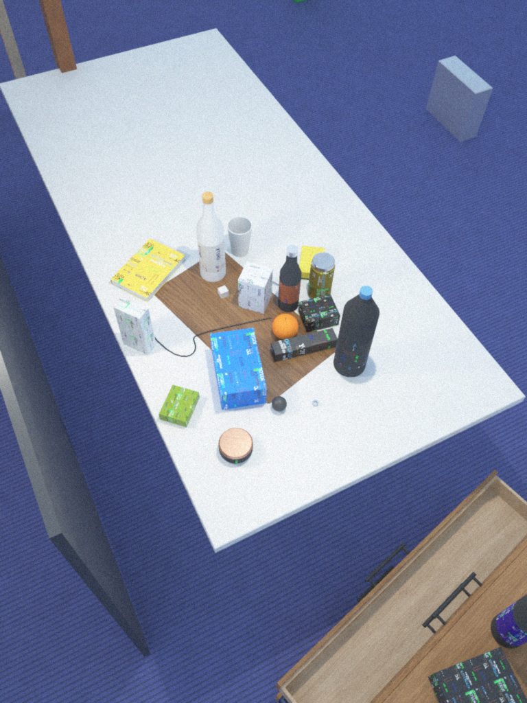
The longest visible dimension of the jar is 0.13 m.
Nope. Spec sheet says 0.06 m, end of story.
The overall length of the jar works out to 0.06 m.
